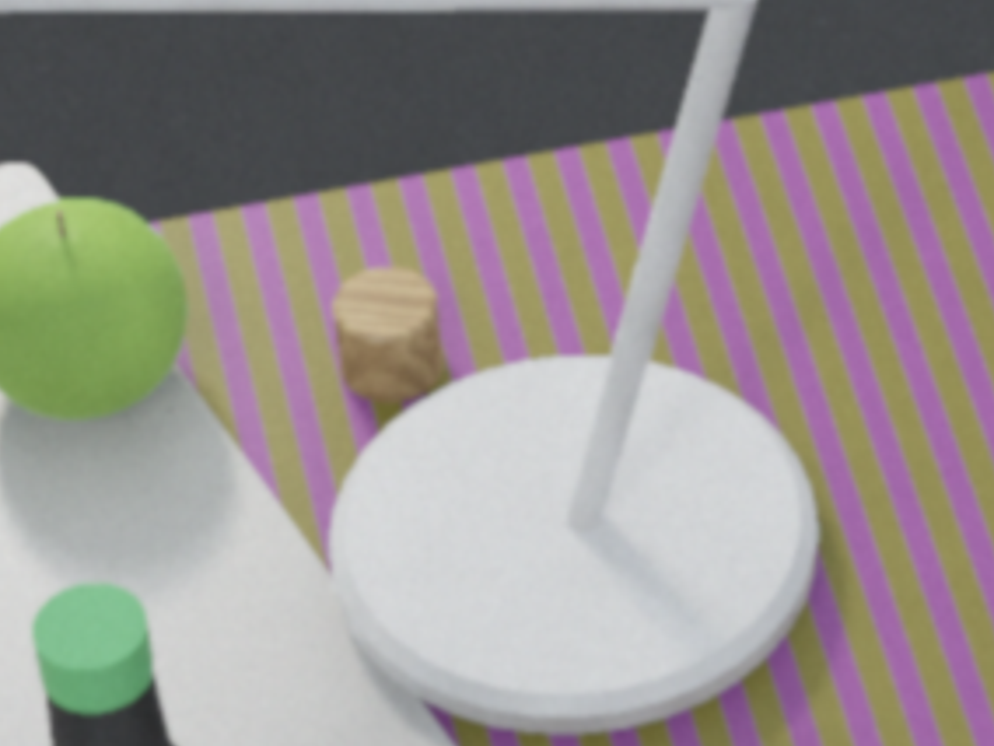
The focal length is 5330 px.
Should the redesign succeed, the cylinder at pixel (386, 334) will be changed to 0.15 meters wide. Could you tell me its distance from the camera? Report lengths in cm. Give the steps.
Actual span: about 3.4 cm
Opposite edges: (336, 340), (440, 328)
Span in the image = sqrt((440 - 336)^2 + (340 - 328)^2) = 105 px
Distance = focal length * actual span / span in the image = 5330 * 3.4 / 105 = 172.6 cm
